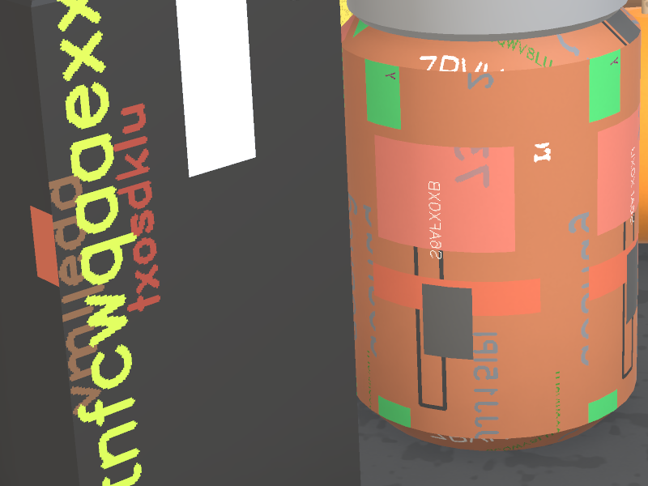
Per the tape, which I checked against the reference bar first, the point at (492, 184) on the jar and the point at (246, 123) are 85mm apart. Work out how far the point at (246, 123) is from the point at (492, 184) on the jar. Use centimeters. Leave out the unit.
8.5
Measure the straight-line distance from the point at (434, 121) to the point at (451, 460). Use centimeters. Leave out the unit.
8.4
